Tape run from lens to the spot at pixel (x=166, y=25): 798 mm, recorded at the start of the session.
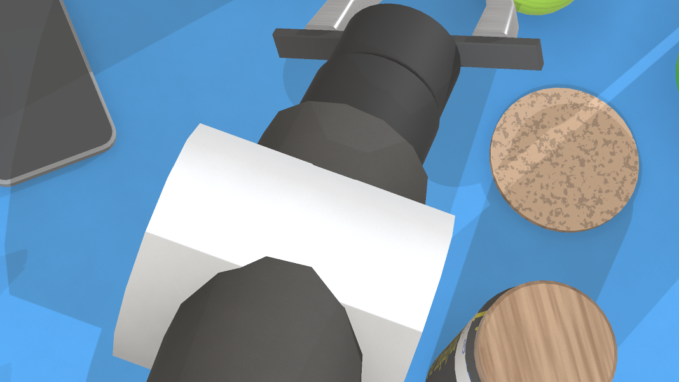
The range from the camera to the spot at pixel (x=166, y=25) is 798 mm.
